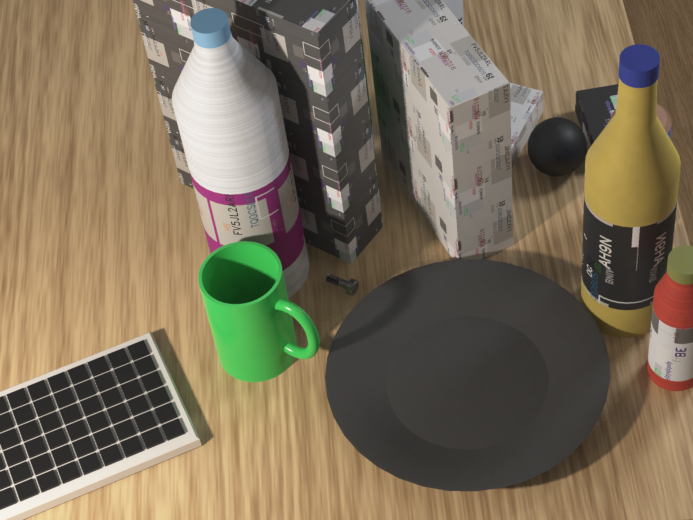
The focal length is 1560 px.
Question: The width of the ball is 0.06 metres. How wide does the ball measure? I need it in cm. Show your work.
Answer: Actual size ~ 6.0 cm (given)
No estimate is needed, so the answer is 6.0 cm.
